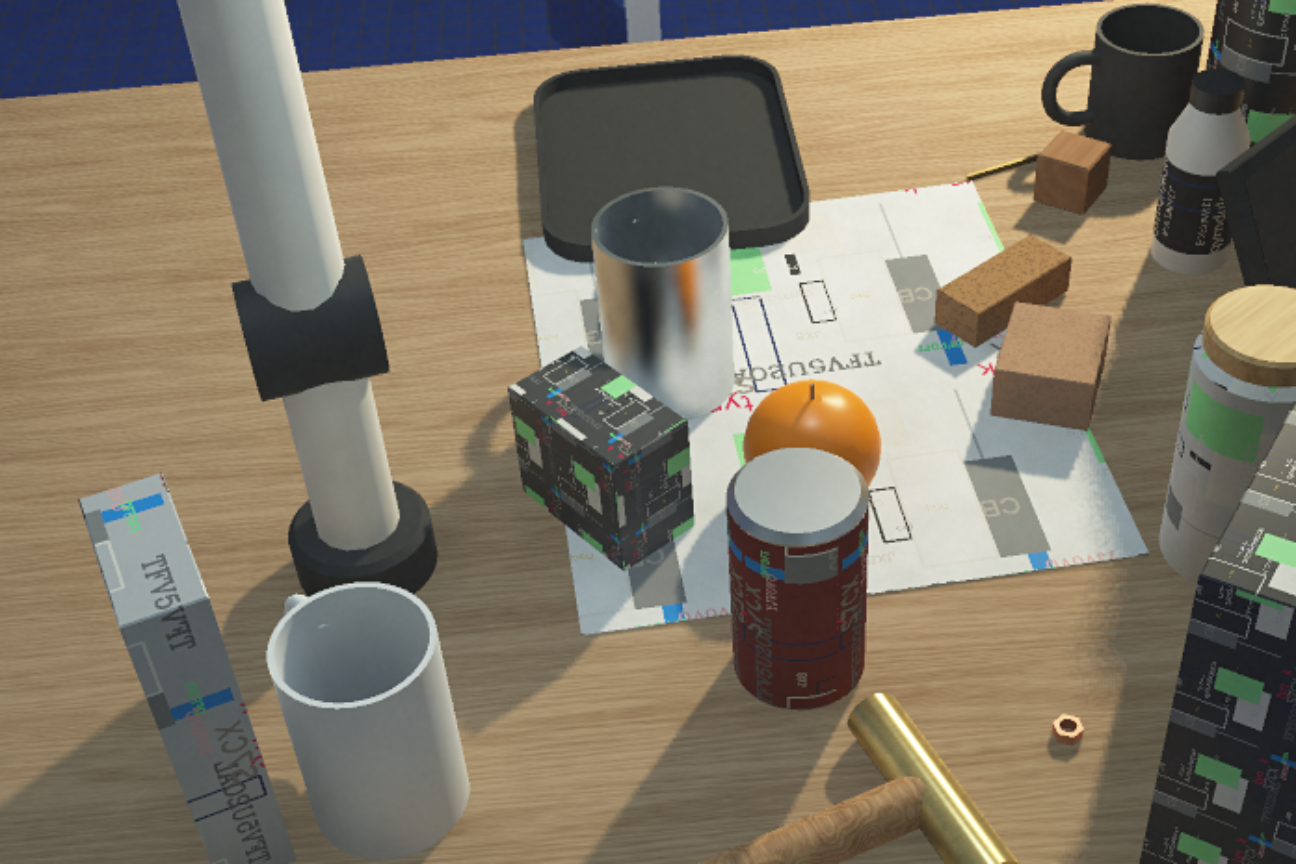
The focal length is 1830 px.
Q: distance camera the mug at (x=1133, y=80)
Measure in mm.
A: 1193 millimeters.
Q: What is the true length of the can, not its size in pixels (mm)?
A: 131 millimeters.
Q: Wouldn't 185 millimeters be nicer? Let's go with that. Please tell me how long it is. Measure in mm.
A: 131 millimeters.
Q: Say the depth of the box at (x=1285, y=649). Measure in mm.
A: 679 millimeters.
